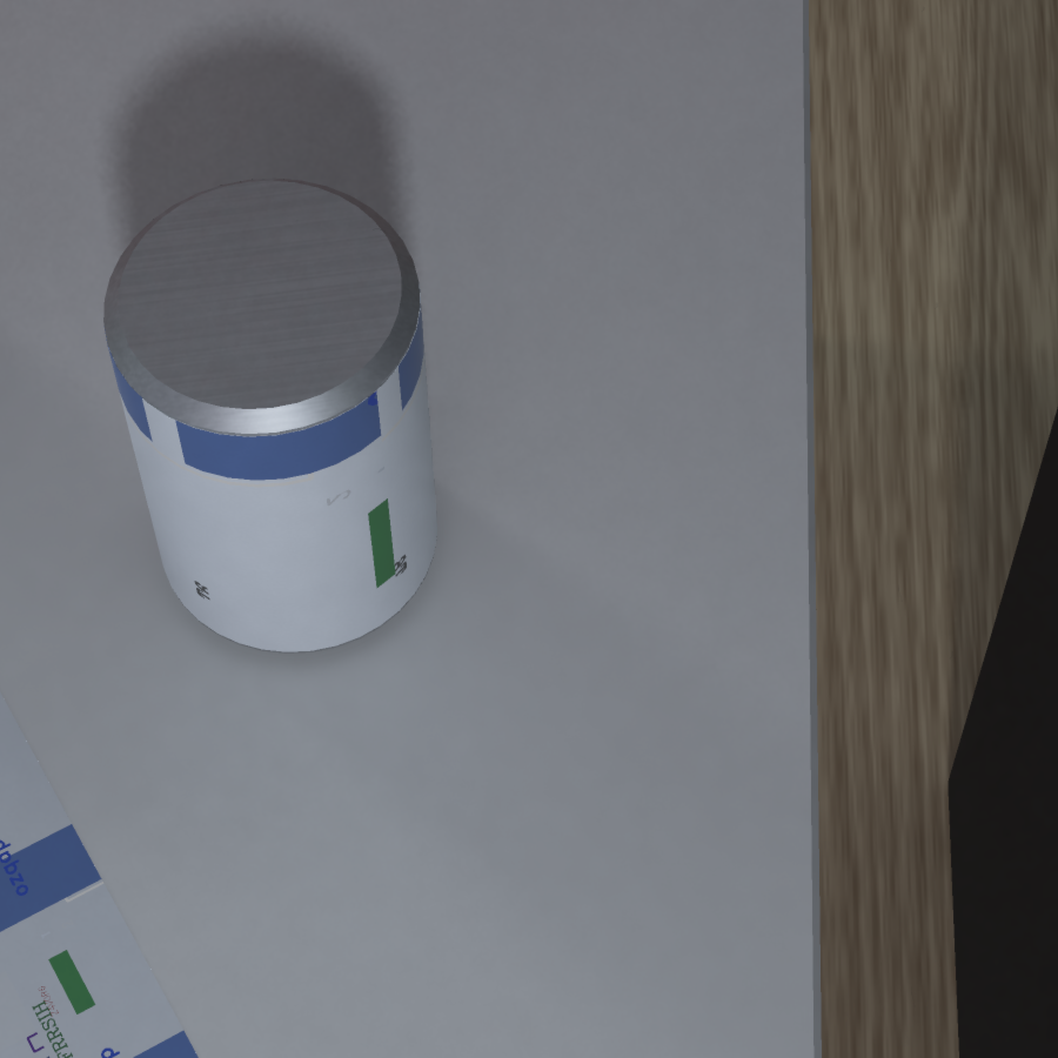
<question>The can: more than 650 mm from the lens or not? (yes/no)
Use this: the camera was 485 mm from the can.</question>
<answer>no</answer>
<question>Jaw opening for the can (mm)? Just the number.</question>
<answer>61</answer>
